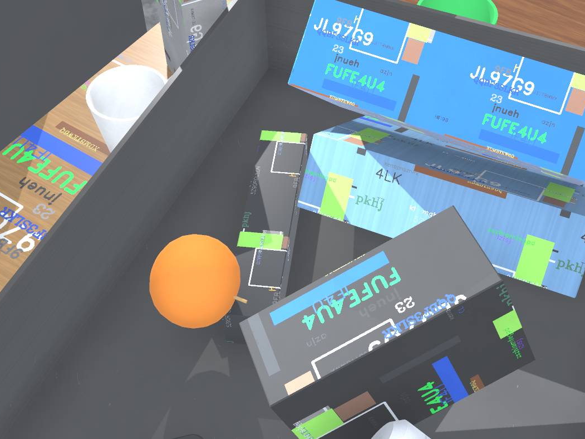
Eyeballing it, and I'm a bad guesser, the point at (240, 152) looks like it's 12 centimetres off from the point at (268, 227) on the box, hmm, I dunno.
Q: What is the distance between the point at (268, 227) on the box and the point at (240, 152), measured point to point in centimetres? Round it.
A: 13 centimetres
